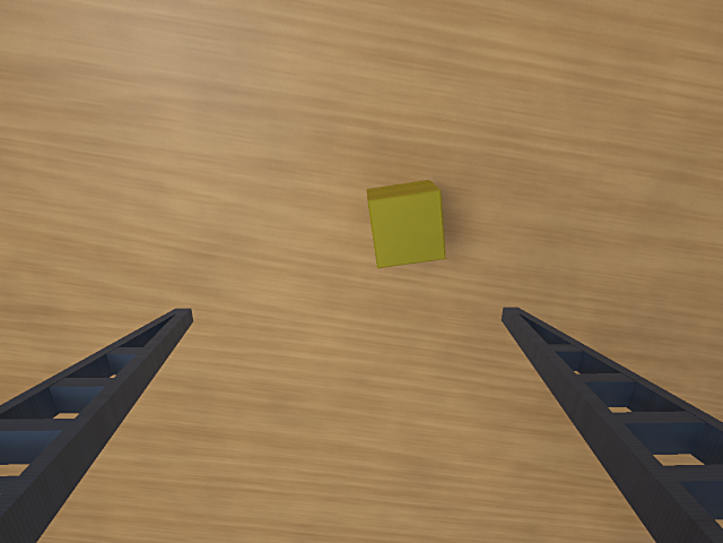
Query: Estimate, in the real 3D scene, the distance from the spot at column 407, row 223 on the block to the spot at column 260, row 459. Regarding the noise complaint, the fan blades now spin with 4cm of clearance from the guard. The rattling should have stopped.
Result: 23.9cm
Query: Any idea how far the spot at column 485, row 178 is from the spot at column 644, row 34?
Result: My estimate is 10.9cm.
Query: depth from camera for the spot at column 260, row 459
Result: Looks like 32.3cm.
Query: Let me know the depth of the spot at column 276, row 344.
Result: 28.3cm or so.
